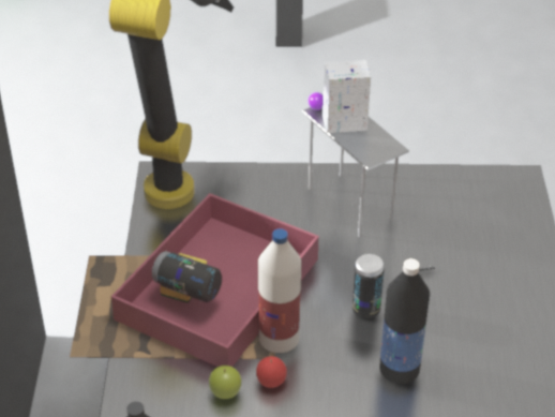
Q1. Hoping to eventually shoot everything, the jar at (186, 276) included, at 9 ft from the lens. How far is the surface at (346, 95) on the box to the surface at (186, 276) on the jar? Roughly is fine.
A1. Around 2 ft.

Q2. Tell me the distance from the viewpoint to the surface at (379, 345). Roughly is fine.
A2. It's about 8 ft away.

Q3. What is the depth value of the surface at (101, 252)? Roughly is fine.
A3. About 12 ft from the camera.

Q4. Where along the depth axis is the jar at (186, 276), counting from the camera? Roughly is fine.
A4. I'd estimate 8 ft.

